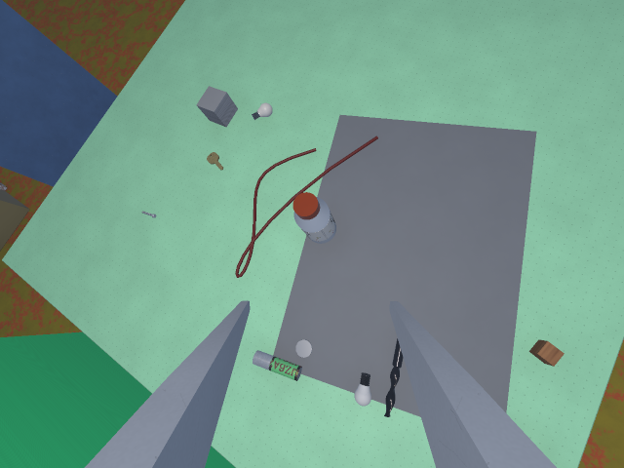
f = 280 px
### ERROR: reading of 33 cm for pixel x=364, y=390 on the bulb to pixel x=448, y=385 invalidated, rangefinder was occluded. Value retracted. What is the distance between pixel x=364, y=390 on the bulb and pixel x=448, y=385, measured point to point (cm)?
31.4 cm

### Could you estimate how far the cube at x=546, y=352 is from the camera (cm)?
30.6 cm

